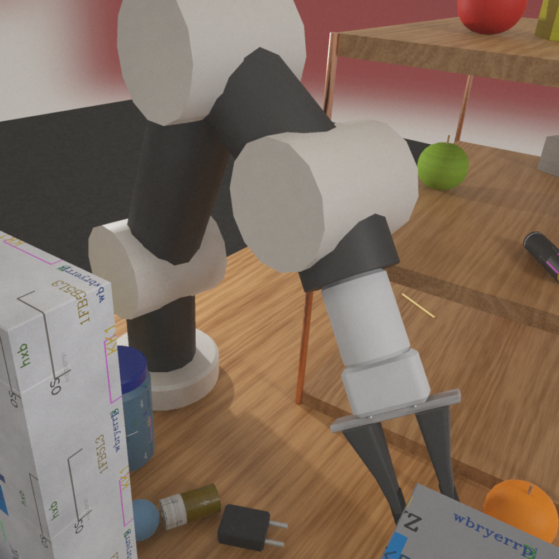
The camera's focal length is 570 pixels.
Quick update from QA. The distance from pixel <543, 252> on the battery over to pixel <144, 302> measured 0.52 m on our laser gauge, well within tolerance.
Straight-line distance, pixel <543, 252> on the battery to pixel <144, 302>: 0.52 m.
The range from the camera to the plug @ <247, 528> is 0.667 m.
